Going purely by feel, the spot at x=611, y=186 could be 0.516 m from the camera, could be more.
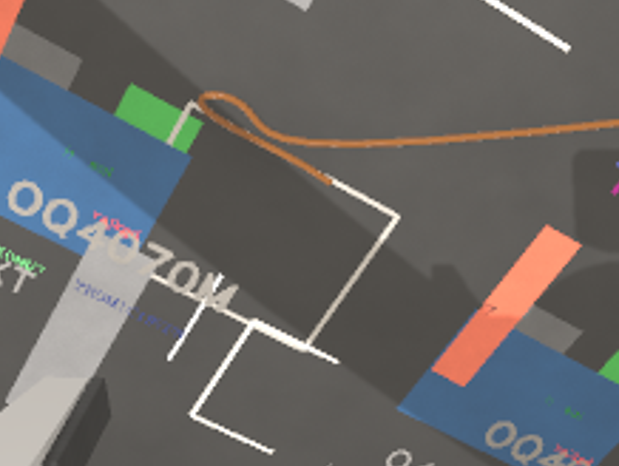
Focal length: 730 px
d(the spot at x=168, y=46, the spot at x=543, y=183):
0.163 m.
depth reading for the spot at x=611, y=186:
0.297 m.
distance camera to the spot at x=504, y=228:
0.313 m.
